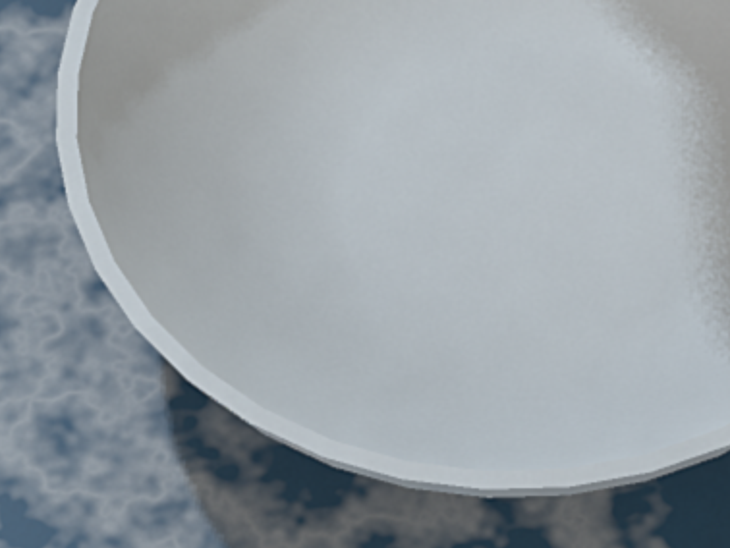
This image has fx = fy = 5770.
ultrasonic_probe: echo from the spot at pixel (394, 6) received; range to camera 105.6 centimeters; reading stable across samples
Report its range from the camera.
105.6 centimeters
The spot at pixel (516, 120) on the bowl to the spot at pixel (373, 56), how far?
approx. 3 centimeters
